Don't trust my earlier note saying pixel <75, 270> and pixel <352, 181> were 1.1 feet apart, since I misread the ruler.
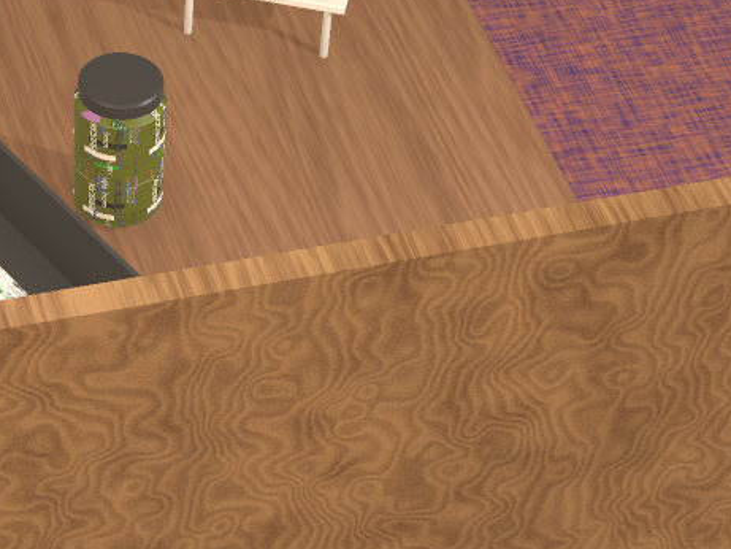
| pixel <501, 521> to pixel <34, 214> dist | 2.1 feet |
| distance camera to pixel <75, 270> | 6.8 feet |
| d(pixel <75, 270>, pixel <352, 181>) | 0.9 feet |
